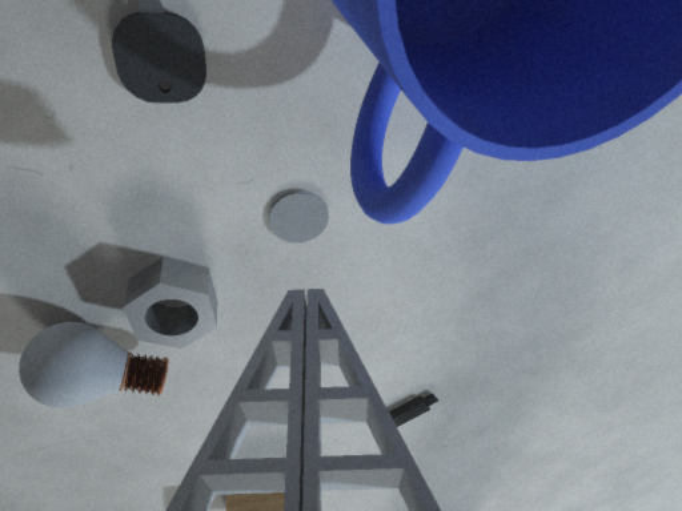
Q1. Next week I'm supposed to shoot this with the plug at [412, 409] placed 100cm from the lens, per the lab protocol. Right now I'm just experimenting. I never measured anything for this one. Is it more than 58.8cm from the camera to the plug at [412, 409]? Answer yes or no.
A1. No.

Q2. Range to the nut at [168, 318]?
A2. Around 21.1cm.

